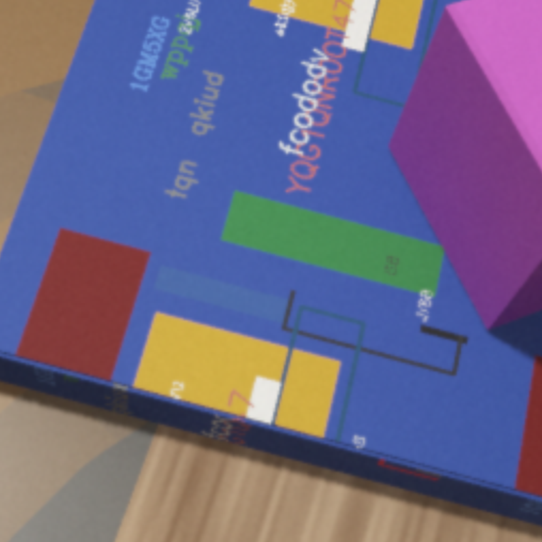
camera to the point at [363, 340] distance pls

Roughly 280 mm.

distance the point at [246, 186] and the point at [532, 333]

Roughly 84 mm.

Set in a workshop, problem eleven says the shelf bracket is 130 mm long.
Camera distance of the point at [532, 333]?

Depth: 287 mm.

